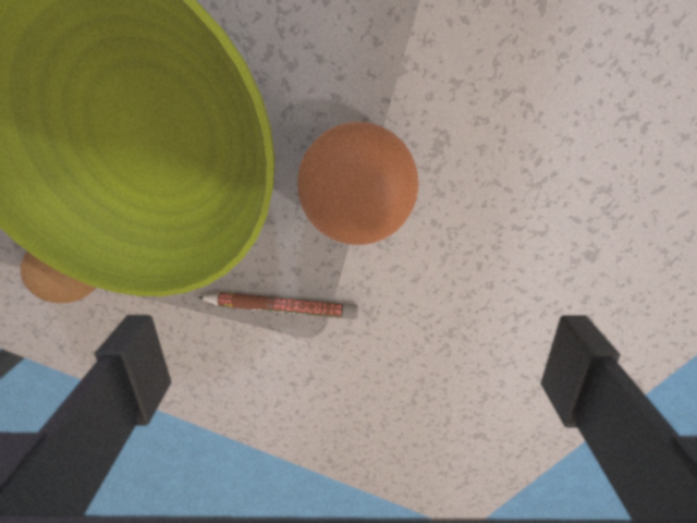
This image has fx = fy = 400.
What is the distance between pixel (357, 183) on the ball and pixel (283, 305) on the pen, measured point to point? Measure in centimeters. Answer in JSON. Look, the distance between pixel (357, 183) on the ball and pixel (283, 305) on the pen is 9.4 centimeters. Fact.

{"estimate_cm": 9.4}

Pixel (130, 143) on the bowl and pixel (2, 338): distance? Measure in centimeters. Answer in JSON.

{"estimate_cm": 16.5}

